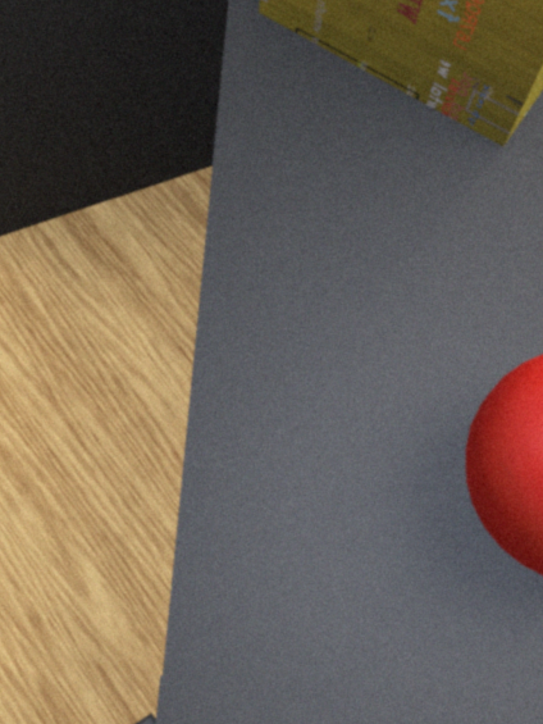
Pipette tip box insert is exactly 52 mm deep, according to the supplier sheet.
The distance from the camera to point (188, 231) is 592 mm.
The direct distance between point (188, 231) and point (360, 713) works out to 392 mm.
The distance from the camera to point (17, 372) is 550 mm.
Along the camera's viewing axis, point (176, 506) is 526 mm out.
